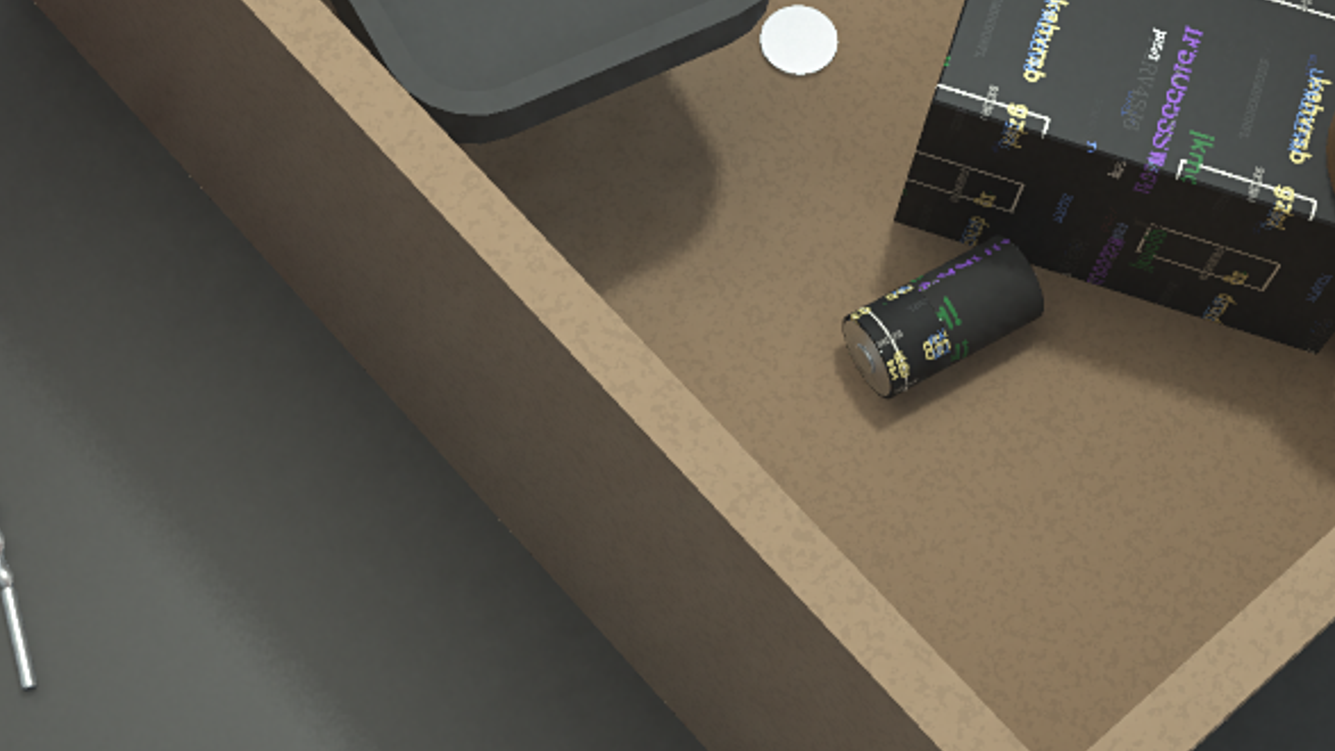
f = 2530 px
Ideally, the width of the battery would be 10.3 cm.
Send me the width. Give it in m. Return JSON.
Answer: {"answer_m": 0.025}
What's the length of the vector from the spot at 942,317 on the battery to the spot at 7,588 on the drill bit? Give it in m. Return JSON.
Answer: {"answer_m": 0.265}
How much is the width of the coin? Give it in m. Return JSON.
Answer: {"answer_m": 0.022}
